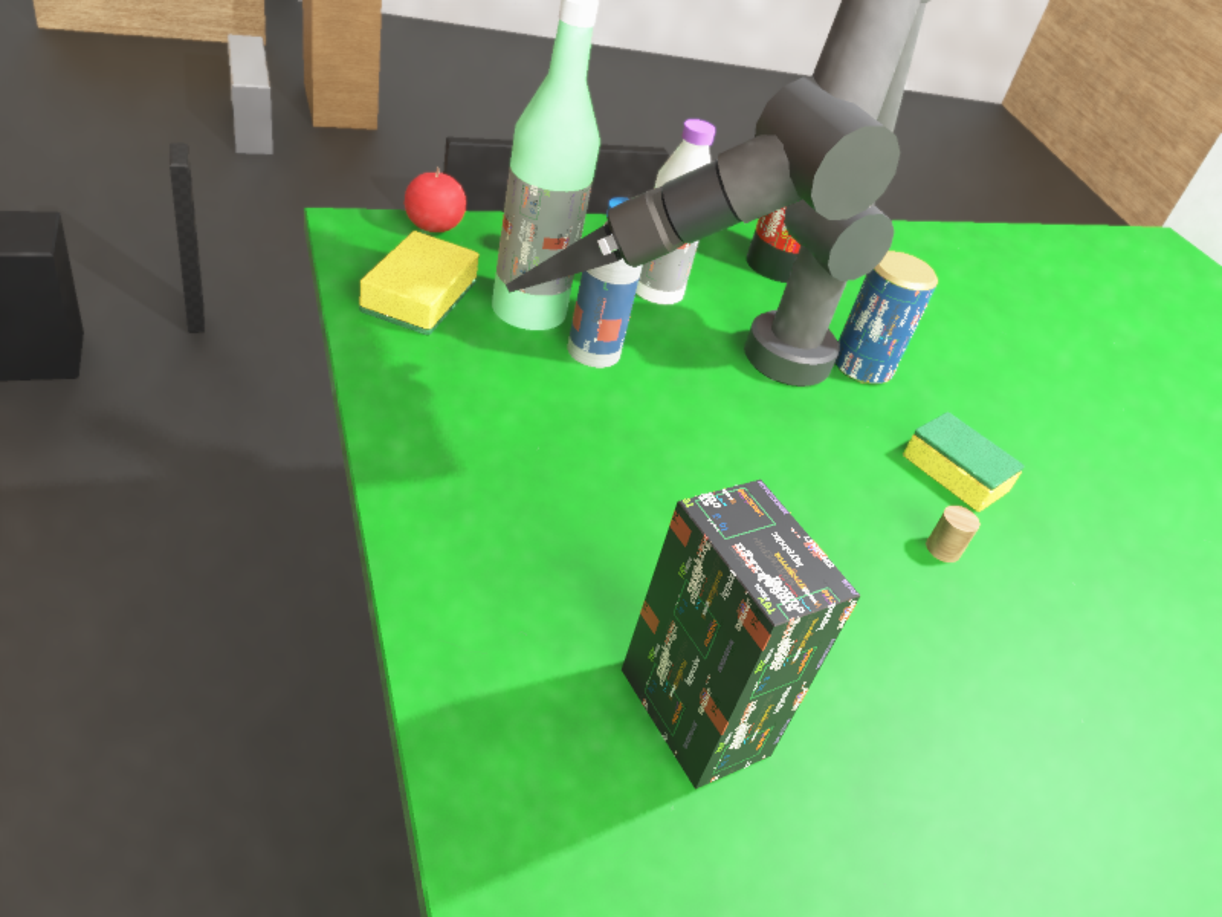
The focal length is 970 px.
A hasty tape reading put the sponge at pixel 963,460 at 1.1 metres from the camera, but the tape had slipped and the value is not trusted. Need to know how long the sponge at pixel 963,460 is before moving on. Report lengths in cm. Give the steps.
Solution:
Depth ≈ 88.5 cm
Opposite edges: (916, 428), (1006, 492)
Span in pixels = √((1006 - 916)² + (492 - 428)²) = 110 px
True span = depth · span in pixels / focal length = 88.5 · 110 / 970 = 10.0 cm
